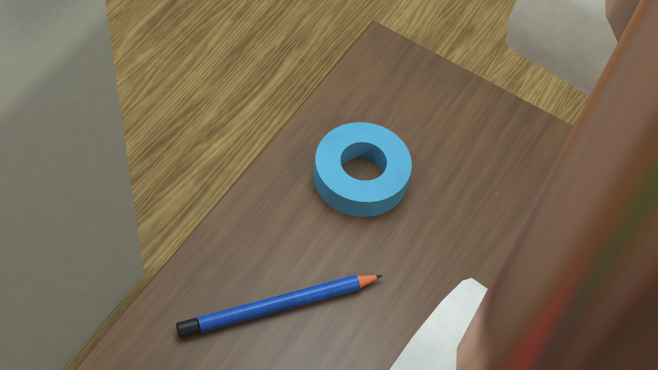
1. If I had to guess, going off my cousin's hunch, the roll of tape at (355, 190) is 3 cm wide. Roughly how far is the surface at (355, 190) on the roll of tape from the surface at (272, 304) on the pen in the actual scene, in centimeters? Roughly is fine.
10 cm.
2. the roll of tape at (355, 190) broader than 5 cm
Yes.
